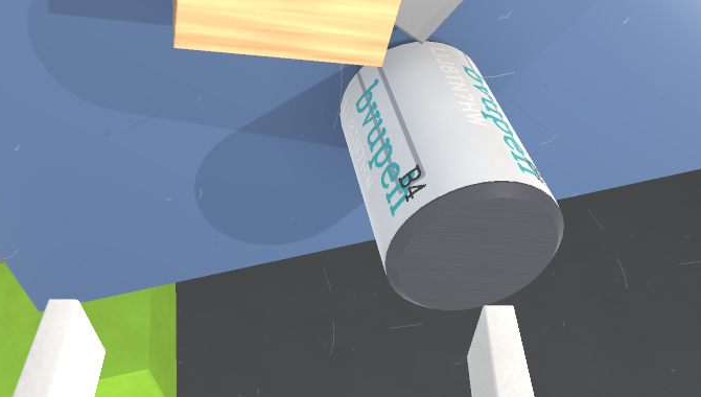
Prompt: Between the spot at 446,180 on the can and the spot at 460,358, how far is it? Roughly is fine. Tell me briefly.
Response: Looks like 52 centimetres.

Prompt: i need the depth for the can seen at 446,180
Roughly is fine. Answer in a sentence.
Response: I'd estimate 26 centimetres.

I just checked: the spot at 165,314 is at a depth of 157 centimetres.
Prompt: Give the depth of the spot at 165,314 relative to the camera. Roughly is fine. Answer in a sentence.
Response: It's 157 centimetres away.

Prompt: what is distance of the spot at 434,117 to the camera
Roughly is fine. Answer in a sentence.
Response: The depth is 29 centimetres.

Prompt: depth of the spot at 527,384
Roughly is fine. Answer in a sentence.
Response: The camera is 11 centimetres from the spot at 527,384.

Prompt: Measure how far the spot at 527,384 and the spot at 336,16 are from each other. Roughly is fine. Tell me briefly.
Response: 17 centimetres

